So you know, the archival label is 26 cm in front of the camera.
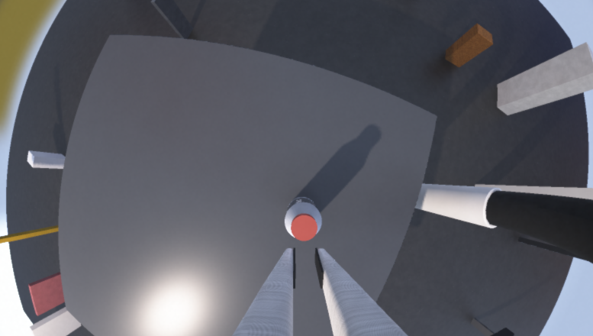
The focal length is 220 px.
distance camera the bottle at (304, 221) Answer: 24.4 cm from the camera.
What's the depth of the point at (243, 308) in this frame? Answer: The point at (243, 308) sits about 36 cm away.
